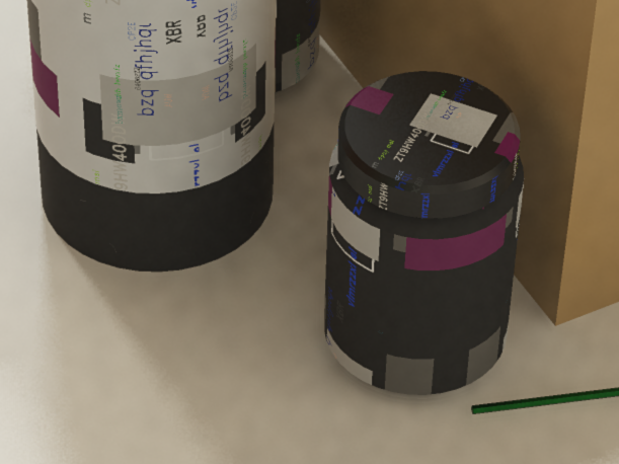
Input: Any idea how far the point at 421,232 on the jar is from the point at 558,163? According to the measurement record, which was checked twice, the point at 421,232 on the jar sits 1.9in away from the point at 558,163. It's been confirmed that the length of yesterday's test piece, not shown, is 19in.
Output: 1.9in
